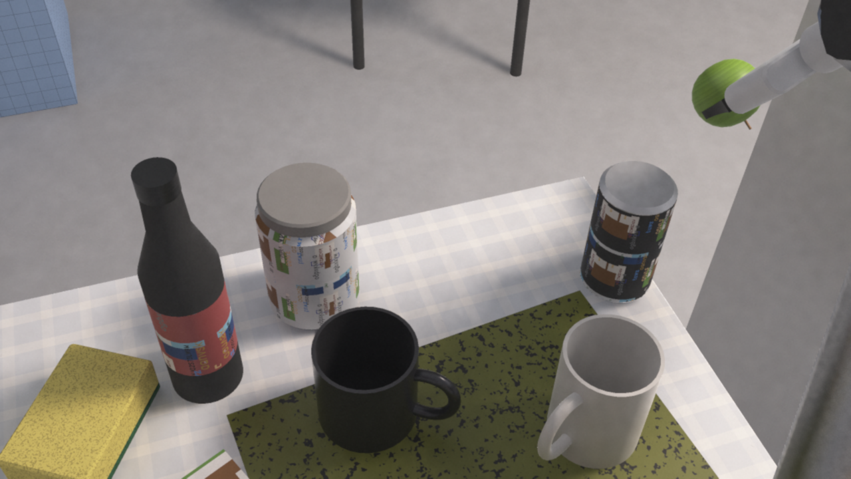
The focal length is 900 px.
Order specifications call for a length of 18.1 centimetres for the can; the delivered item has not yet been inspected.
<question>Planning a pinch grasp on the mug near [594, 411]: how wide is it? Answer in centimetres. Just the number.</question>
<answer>7.1</answer>
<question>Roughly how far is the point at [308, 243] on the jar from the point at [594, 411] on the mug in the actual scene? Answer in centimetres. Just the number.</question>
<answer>25.6</answer>
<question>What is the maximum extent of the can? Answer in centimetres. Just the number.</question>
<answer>13.1</answer>
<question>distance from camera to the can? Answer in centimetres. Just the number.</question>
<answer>75.7</answer>
